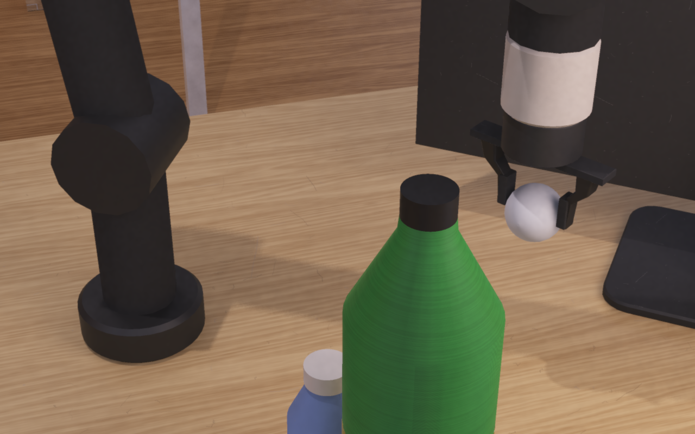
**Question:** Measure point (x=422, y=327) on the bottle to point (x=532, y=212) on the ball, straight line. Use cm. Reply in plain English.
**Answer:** The 3D distance between point (x=422, y=327) on the bottle and point (x=532, y=212) on the ball comes to 25.4 cm.

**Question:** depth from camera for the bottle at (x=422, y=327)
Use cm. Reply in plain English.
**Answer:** In camera coordinates, the bottle at (x=422, y=327) has a depth of 59.9 cm.

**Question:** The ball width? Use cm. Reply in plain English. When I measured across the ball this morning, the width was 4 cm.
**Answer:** In reality, the ball is 4 cm wide.

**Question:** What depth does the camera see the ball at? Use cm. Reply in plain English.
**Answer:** Seen from the camera, the ball lies at a depth of 89.1 cm.

